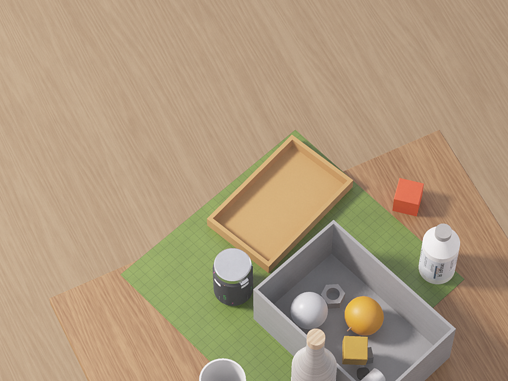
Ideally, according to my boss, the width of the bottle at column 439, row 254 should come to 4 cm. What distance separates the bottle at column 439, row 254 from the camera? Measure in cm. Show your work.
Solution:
Physical size ≈ 6.6 cm
Edge pixels: (421, 250), (457, 257)
Size in the image = √((457 - 421)² + (257 - 250)²) = 37 px
Focal length ≈ 1840 px
Depth = focal length × physical size / size in the image = 1840 × 6.6 / 37 = 328.2 cm
